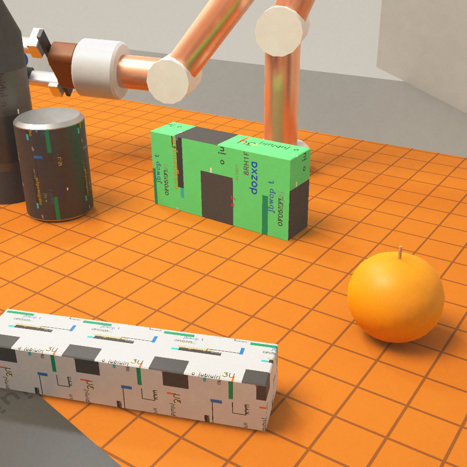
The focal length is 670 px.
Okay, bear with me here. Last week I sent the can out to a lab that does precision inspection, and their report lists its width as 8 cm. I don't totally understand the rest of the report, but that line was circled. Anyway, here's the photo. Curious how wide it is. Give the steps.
Physical size = 8.0 cm (from the question)
No estimate is needed, so the answer is 8.0 cm.
